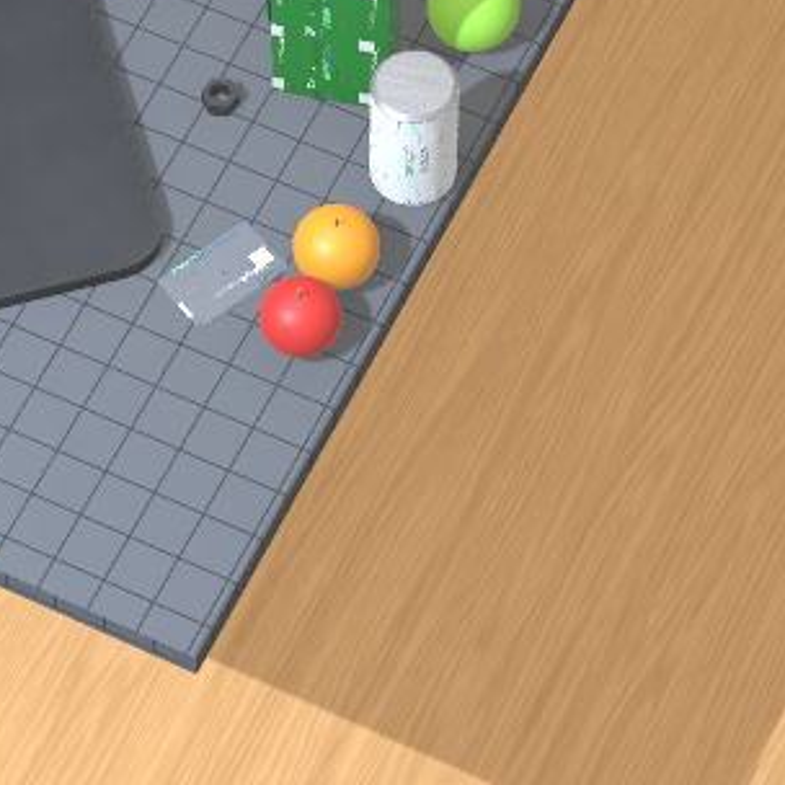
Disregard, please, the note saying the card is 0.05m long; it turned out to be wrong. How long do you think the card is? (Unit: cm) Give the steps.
Distance ≈ 351.9 cm
Opposite edges: (179, 304), (264, 245)
Apparent size = sqrt((264 - 179)^2 + (304 - 245)^2) = 103 px
Focal length ≈ 4660 px
Actual size = distance * apparent size / focal length = 351.9 * 103 / 4660 = 7.8 cm
